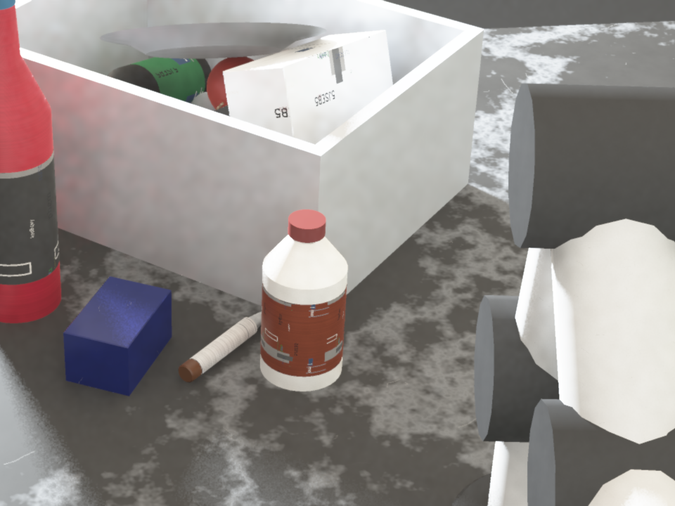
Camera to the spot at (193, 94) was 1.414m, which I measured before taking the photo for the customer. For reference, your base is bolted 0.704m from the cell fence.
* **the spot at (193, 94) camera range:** 1.414m
